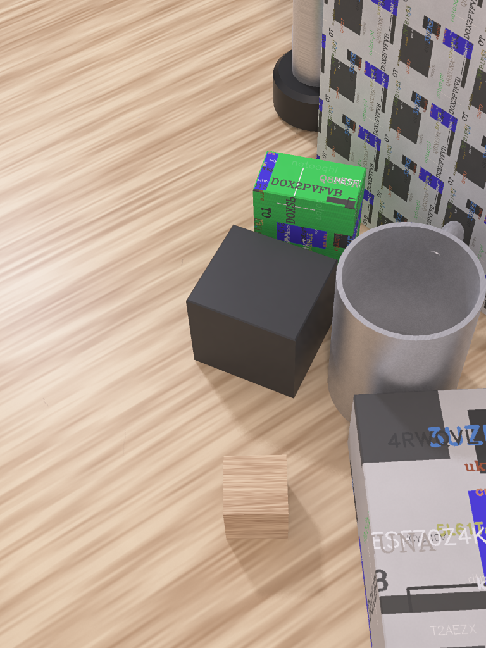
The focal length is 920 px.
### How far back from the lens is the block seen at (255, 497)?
49.8 centimeters

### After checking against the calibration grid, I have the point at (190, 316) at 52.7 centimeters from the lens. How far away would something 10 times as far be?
527 centimeters

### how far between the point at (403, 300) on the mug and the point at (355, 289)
3.8 centimeters

